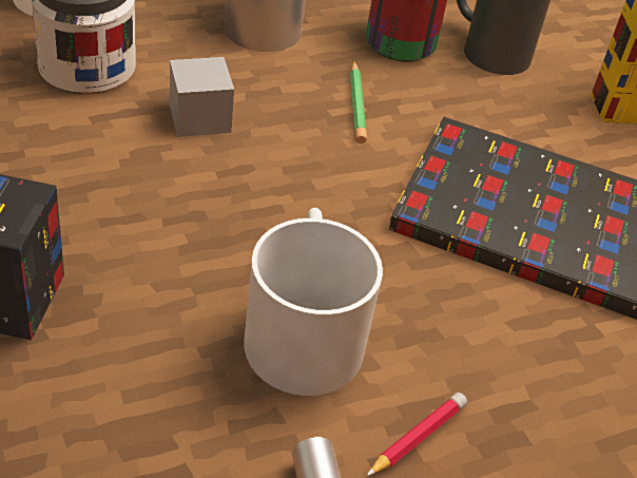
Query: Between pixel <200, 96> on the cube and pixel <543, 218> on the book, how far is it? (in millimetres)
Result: ~302 millimetres
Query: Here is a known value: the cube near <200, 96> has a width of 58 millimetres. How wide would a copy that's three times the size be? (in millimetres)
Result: 174 millimetres
